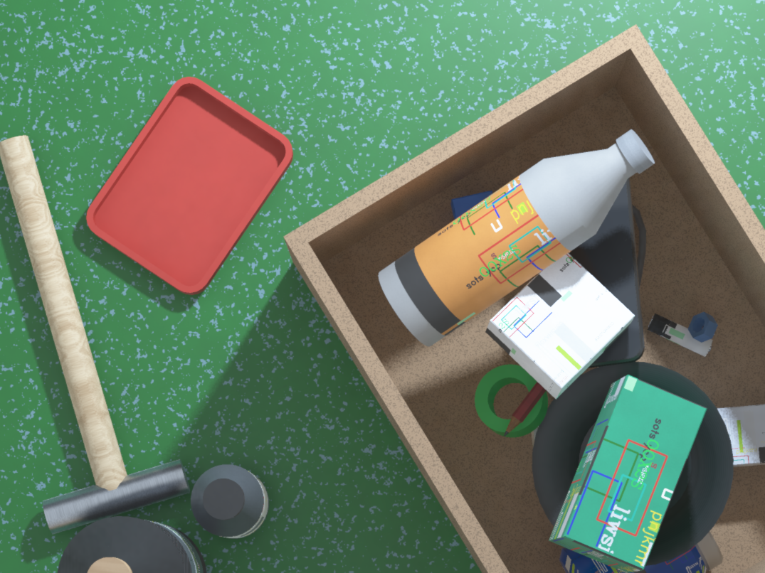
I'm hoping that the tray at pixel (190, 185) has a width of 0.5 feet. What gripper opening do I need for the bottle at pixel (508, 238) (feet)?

0.2 feet

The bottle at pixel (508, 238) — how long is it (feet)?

0.7 feet

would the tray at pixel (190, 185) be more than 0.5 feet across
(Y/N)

N

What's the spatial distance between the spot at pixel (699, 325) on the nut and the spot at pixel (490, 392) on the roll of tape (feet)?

0.6 feet

